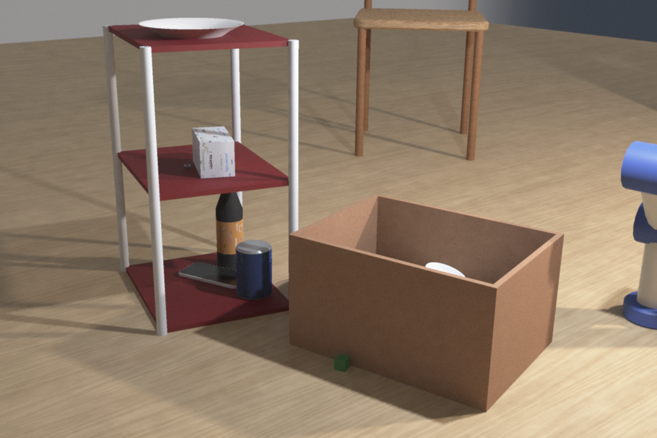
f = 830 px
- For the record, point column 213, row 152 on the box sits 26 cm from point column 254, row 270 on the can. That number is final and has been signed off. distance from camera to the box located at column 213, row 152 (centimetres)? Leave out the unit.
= 161
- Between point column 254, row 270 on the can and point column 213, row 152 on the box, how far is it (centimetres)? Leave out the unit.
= 26
